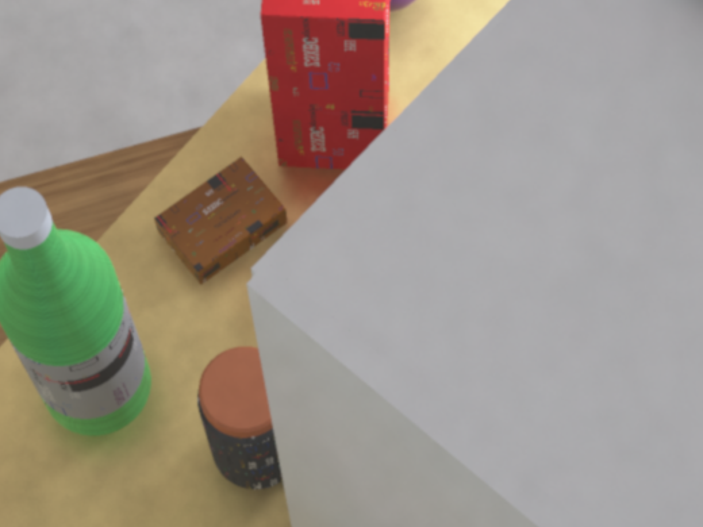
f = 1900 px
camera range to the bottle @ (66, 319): 1115 millimetres.
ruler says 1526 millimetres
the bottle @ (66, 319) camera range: 1526 millimetres.
